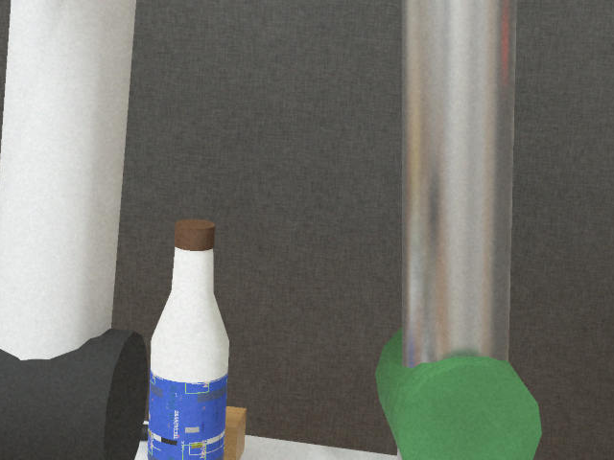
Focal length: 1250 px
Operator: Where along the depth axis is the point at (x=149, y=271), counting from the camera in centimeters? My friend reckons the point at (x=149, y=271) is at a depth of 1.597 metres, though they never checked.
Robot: 149.5 cm
